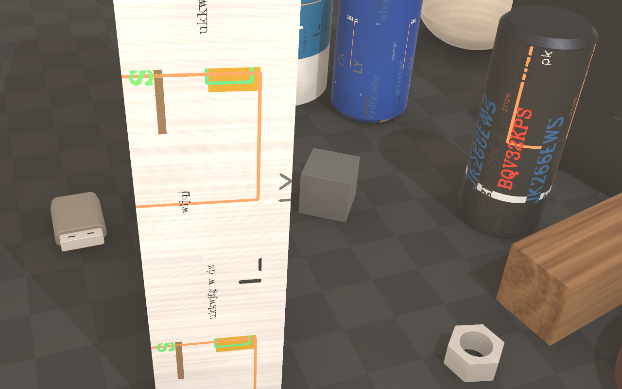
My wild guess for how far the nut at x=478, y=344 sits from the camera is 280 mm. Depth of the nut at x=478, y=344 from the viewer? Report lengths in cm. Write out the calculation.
True size ≈ 2.5 cm
Edges: (448, 346), (499, 360)
Size in pixels = √((499 - 448)² + (360 - 346)²) = 53 px
Focal length ≈ 730 px
Distance = focal length × true size / size in pixels = 730 × 2.5 / 53 = 34.4 cm
